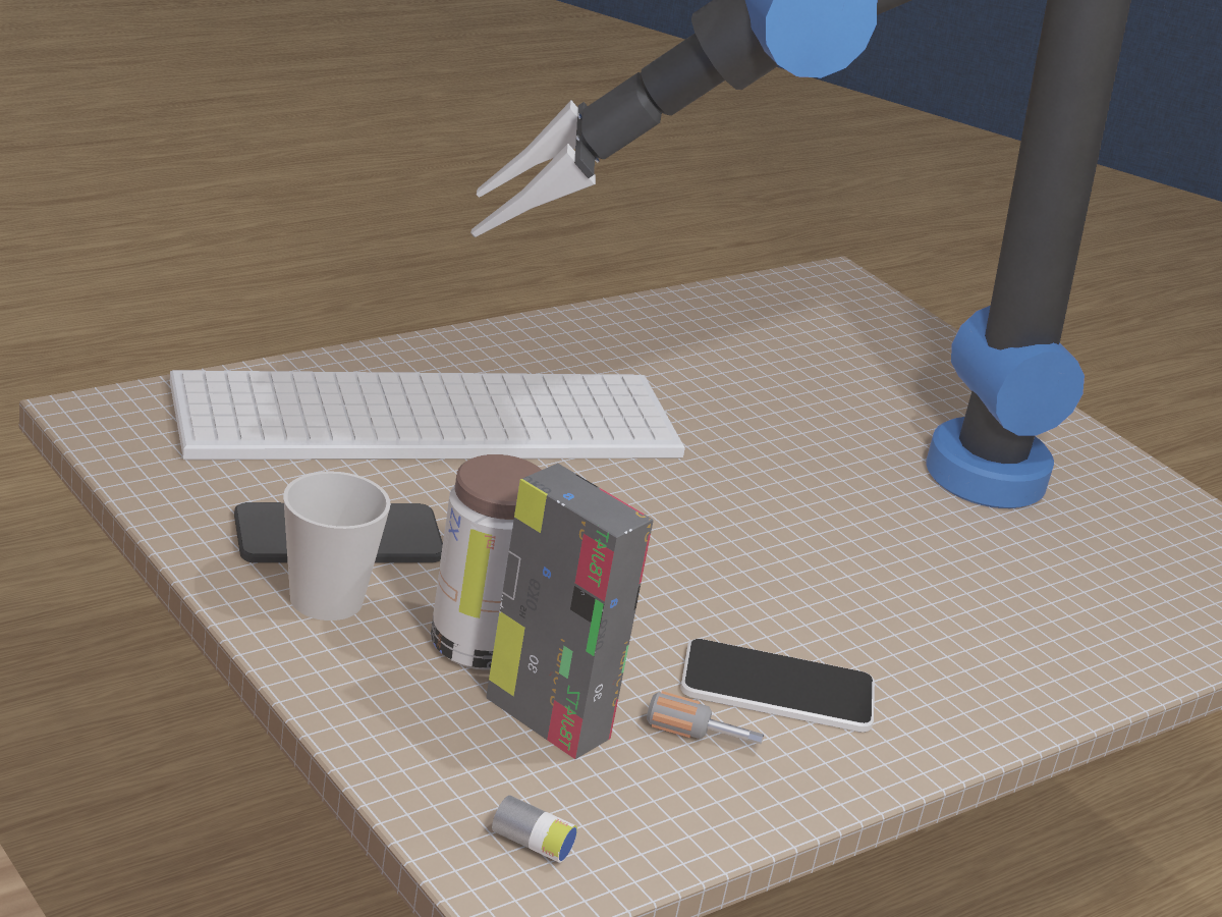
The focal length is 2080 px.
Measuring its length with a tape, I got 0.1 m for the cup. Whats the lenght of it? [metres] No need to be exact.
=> 0.1 m.
